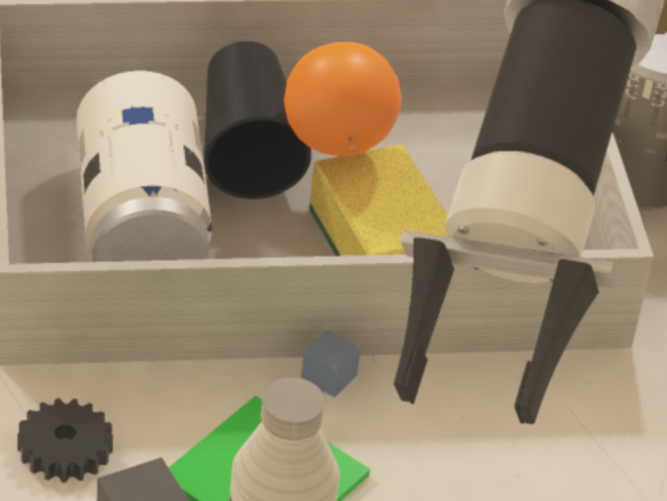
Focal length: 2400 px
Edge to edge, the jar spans 0.07 meters.
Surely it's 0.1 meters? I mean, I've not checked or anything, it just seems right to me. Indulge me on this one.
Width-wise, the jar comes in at 0.07 meters.
